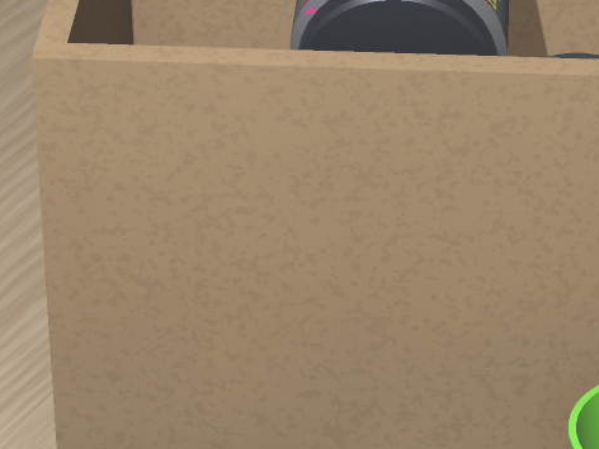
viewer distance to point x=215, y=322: 1190 mm
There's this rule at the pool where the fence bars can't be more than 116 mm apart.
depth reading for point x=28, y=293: 1380 mm
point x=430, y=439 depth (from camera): 1215 mm
